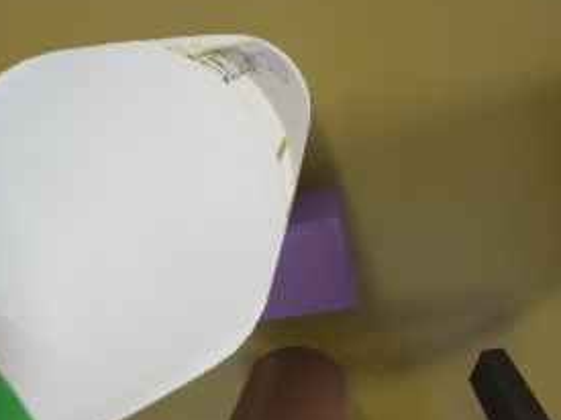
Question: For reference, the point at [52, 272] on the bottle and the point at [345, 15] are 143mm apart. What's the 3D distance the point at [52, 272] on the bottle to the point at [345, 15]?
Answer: 143mm.

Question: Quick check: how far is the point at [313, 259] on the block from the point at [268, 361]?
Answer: 71mm.

